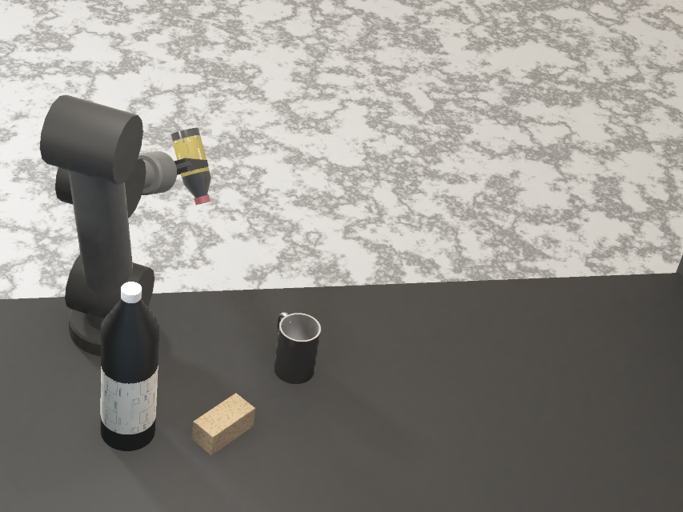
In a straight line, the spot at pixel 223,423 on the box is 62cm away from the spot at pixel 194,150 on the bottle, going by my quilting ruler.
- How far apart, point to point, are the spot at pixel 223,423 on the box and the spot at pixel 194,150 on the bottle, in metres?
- 0.62 m.
